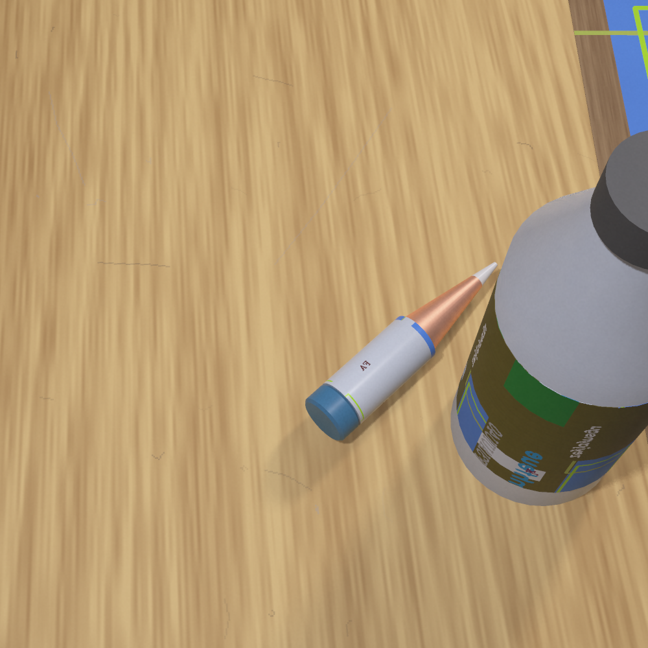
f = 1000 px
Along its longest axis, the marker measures 90 mm.
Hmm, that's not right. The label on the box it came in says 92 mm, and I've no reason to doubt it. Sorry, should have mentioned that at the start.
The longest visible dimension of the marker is 92 mm.
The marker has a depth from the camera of 346 mm.
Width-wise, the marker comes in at 19 mm.
